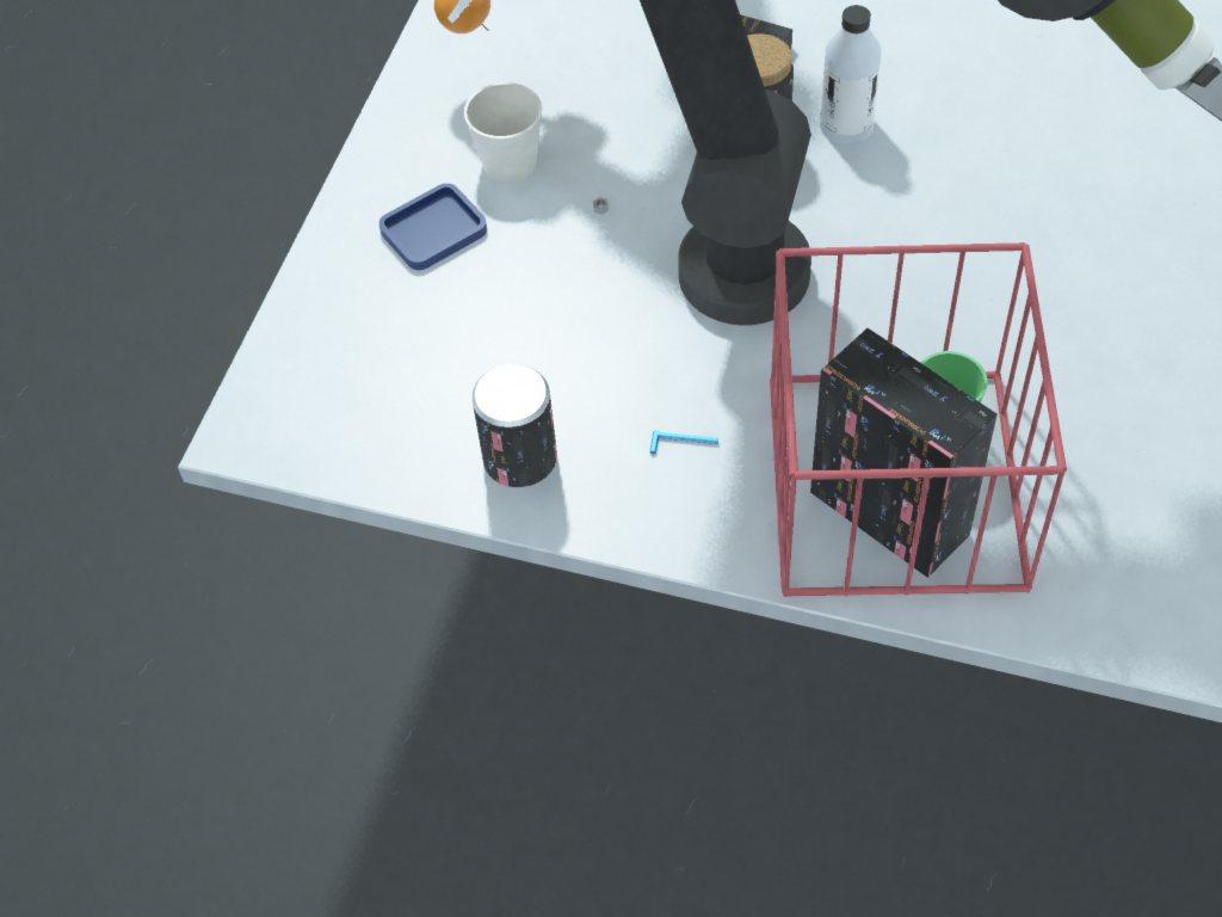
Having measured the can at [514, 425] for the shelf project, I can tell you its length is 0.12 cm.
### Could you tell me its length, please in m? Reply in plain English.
I think there's been a mix-up: it looks like 0.12 m, not 0.12 cm.

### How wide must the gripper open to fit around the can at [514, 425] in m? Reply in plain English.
Around 0.07 m across.

